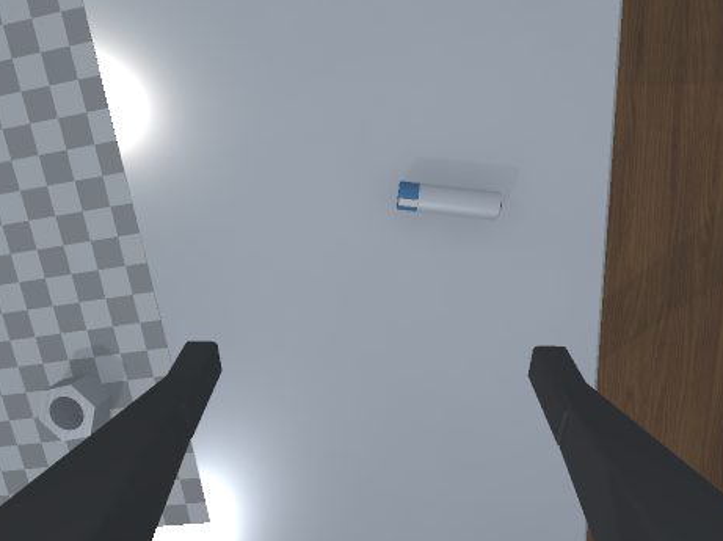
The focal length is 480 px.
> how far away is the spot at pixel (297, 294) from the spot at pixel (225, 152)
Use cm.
8.5
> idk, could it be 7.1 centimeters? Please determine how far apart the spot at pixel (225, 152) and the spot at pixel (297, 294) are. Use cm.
8.5
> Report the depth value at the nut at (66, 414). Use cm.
28.8
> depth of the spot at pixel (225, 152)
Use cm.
25.5
